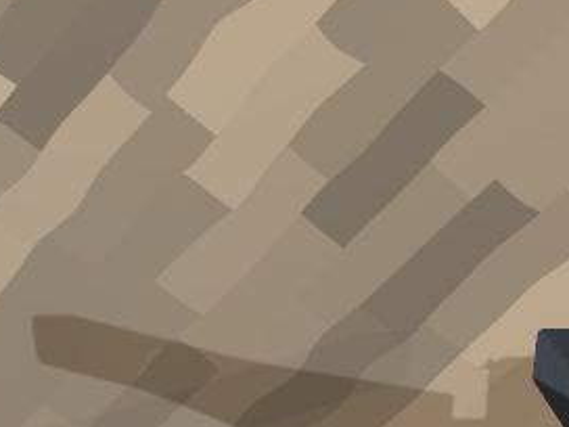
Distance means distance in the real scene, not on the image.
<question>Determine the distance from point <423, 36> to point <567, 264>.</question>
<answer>0.05 metres.</answer>
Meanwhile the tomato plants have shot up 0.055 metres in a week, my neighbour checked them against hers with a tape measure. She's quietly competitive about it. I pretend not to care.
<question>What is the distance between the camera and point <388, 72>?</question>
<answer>0.13 metres.</answer>
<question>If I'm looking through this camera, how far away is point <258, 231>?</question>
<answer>0.14 metres.</answer>
